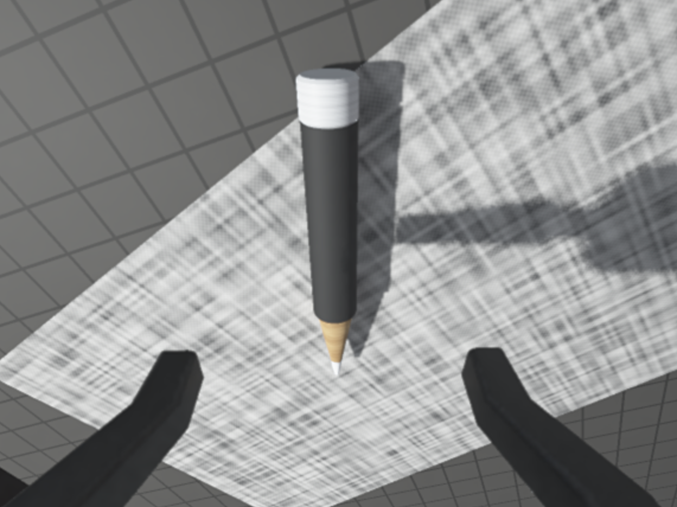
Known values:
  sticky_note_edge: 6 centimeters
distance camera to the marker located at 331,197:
13 centimeters
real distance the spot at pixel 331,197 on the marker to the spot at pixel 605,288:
14 centimeters
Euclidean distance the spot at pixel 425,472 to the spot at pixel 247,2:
28 centimeters
